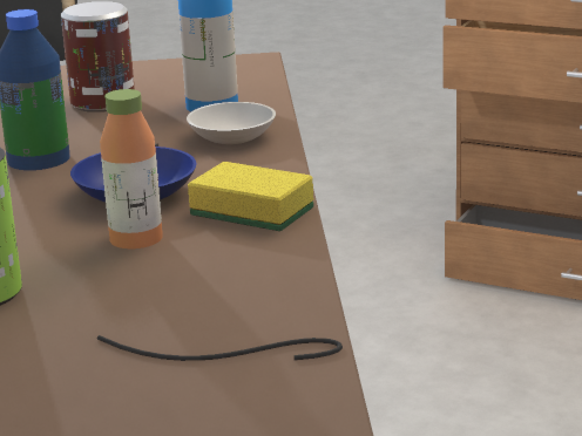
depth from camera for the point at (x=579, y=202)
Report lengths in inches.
117.4
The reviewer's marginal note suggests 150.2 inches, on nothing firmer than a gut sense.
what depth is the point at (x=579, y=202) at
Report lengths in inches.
117.4
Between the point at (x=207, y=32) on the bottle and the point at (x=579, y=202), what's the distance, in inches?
66.1
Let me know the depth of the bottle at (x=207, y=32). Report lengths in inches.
57.9
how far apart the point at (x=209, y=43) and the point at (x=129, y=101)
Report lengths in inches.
14
